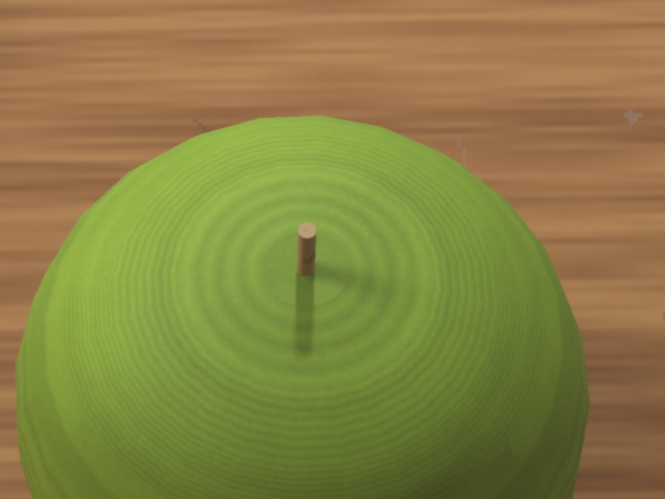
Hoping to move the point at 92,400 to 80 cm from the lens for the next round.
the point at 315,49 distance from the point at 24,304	6.7 cm.
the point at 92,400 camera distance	55.7 cm.
